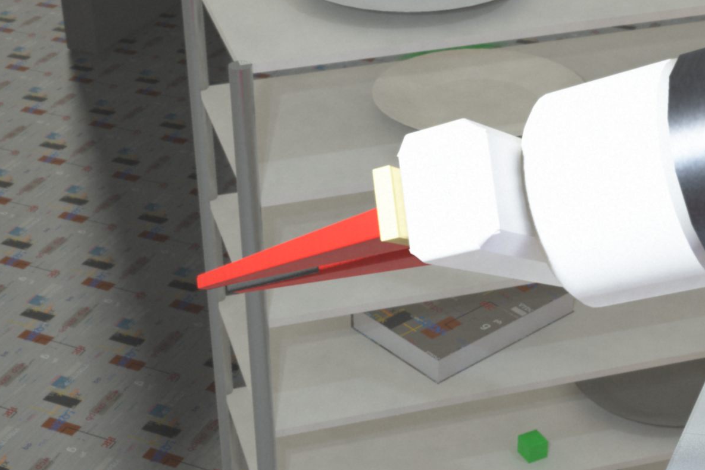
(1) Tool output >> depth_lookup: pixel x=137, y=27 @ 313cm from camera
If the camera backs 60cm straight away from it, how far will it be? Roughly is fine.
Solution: That would be 373cm.
